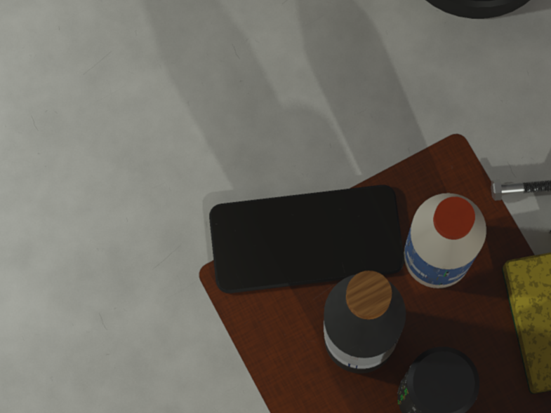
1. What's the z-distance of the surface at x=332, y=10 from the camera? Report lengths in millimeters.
1125 mm
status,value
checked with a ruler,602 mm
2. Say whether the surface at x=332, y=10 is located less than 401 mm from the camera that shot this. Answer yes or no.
no
